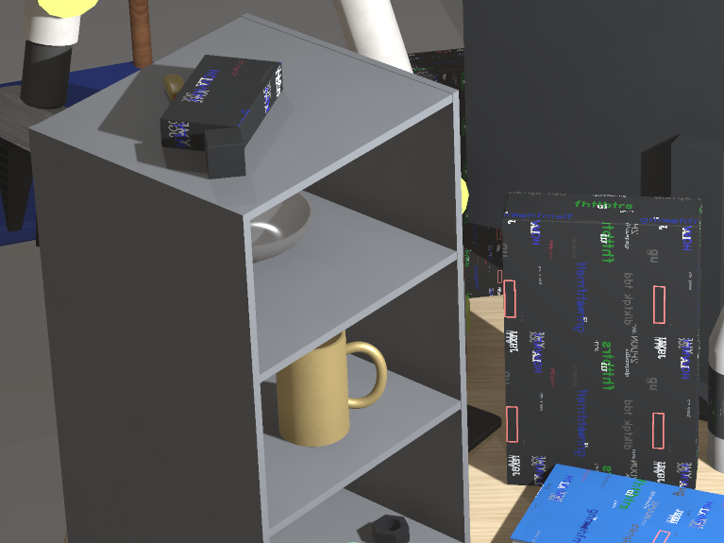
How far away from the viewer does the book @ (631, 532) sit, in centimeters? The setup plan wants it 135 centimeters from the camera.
337 centimeters
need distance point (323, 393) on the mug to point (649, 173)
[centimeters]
51 centimeters
